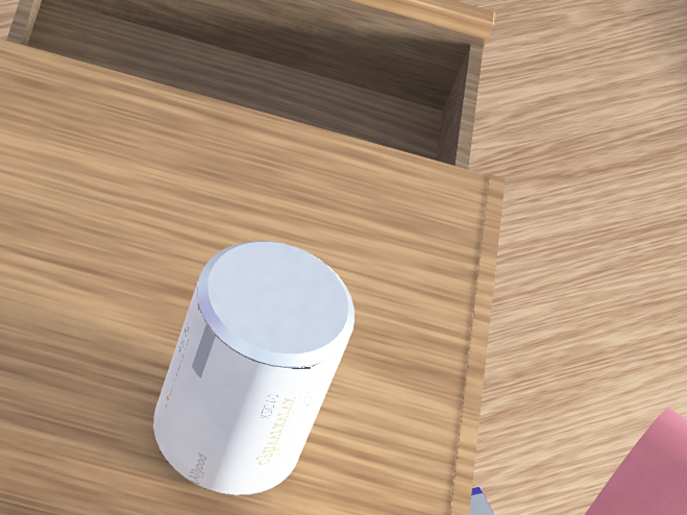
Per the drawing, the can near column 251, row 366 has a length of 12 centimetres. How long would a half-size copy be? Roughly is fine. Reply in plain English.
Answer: Going by the figure you gave, it's 6 centimetres.
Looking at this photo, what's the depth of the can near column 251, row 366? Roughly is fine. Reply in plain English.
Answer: Measured from the camera, the can near column 251, row 366 is 96 centimetres away.
